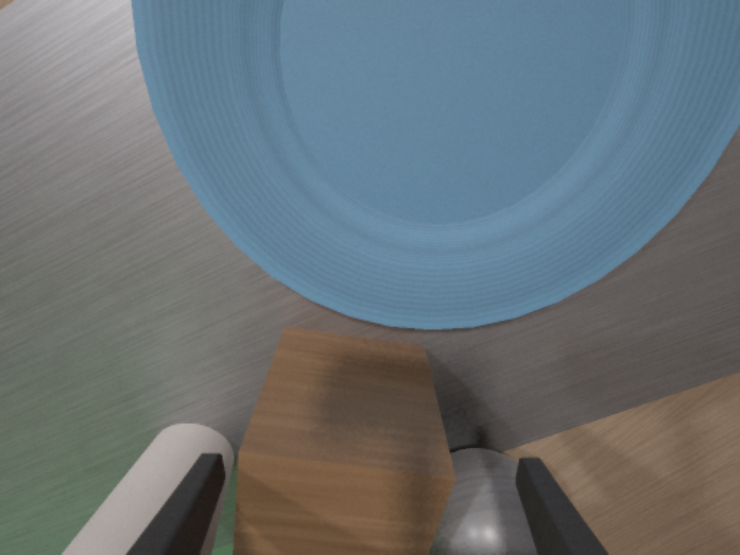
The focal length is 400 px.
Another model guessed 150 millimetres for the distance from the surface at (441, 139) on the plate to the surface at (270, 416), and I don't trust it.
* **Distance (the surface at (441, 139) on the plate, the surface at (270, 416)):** 128 millimetres
